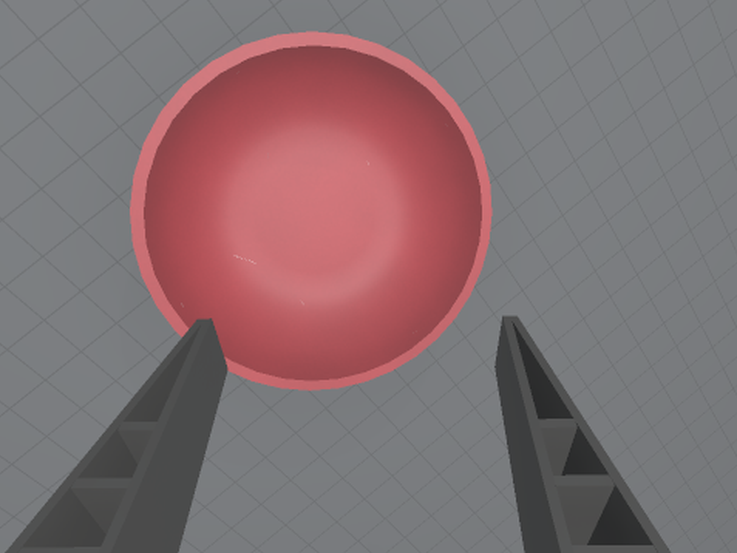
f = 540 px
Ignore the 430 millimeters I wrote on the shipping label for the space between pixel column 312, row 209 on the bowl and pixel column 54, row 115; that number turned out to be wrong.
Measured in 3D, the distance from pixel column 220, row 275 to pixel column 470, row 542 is 150 millimeters.
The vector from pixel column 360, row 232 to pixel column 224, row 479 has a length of 96 millimeters.
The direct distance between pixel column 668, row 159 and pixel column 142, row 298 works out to 182 millimeters.
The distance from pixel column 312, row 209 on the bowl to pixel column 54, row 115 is 71 millimeters.
